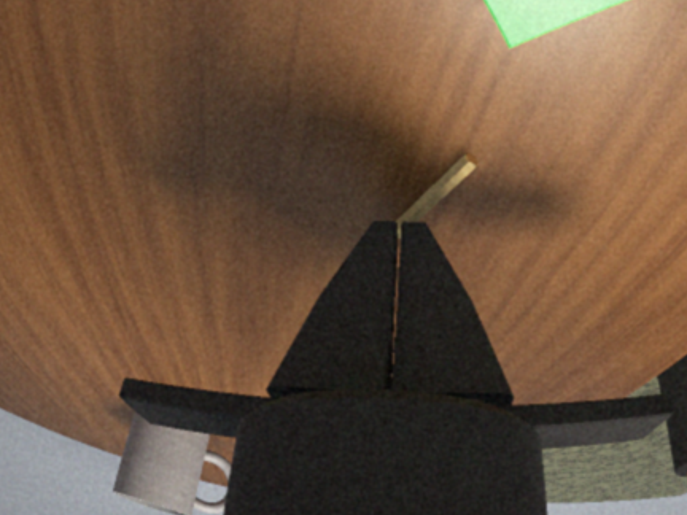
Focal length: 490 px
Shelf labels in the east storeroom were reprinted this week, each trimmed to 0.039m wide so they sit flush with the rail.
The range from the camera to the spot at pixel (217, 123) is 0.137m.
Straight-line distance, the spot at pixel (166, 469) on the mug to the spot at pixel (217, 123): 0.313m.
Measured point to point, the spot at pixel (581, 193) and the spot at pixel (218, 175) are 0.115m apart.
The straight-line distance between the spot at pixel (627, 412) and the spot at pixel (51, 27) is 0.184m.
